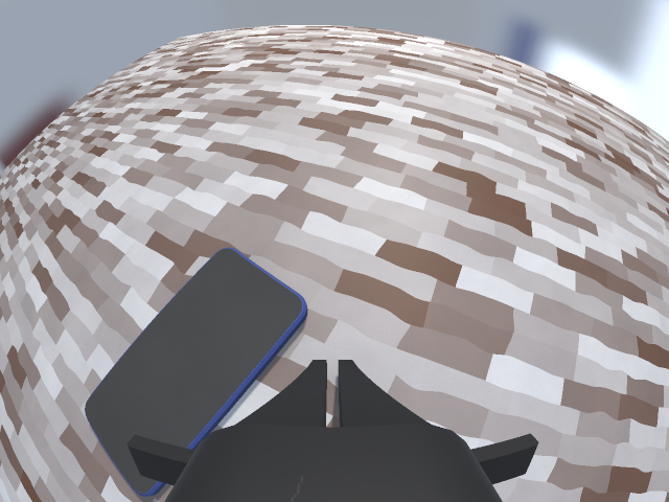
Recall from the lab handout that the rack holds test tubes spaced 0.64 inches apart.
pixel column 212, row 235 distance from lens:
7.4 inches
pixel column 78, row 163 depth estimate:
10.9 inches
